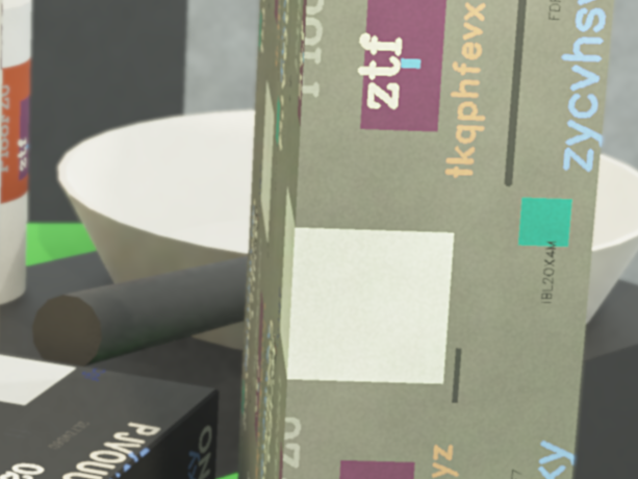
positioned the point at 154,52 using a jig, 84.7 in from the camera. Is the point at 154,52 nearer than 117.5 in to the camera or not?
Yep
